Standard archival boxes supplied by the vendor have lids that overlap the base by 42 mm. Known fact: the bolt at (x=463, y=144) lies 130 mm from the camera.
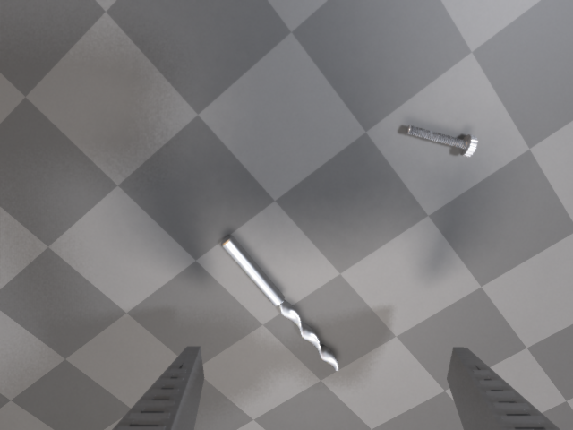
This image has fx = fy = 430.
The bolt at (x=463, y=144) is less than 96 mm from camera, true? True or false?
False
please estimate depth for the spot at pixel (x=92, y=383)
179 mm
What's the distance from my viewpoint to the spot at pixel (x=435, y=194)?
142 mm
